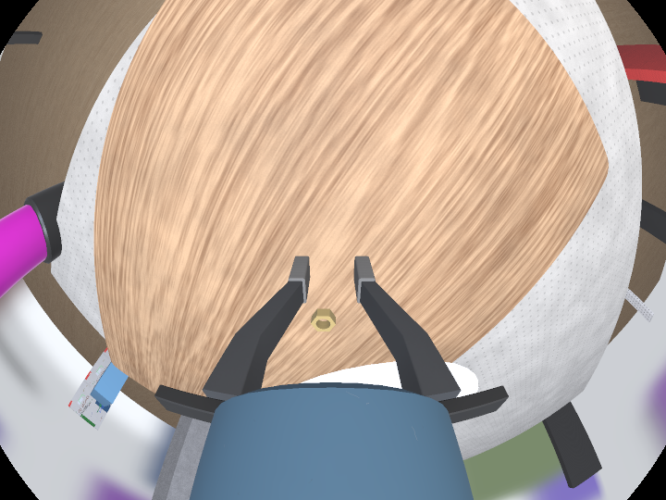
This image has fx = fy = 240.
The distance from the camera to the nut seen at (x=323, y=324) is 178 millimeters.
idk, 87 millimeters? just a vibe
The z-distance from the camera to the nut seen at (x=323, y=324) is 178 millimeters.
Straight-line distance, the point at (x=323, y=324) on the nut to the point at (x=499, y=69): 219 millimeters.
